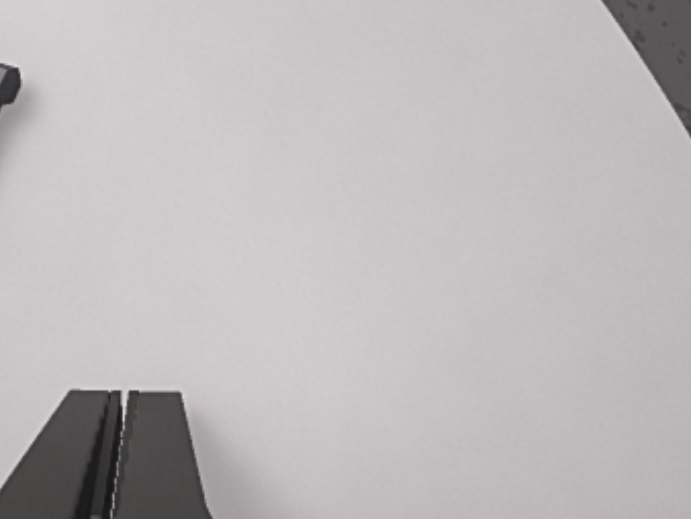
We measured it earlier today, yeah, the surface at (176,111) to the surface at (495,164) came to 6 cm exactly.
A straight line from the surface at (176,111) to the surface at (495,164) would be 6 cm long.
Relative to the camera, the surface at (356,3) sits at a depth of 13.5 cm.
